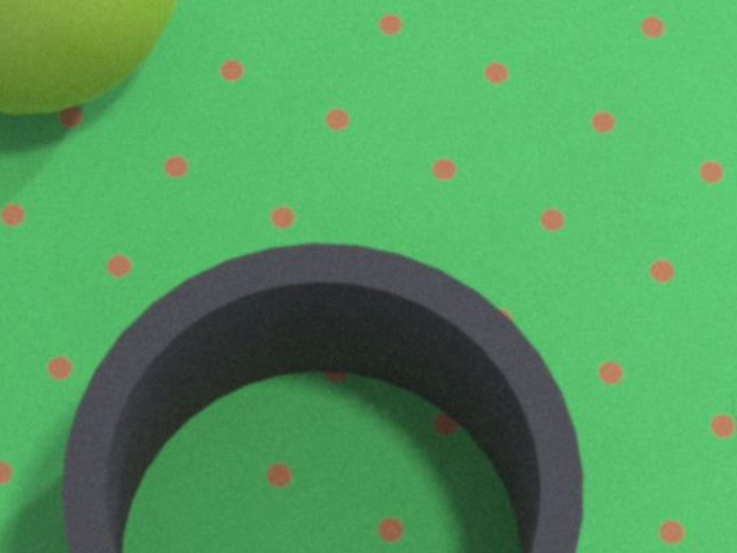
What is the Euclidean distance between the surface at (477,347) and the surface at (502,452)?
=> 34 mm
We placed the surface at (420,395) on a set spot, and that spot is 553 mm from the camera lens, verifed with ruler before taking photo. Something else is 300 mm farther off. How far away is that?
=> 853 mm
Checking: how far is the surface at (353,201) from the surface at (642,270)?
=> 59 mm
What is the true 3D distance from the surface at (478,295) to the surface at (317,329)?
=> 38 mm
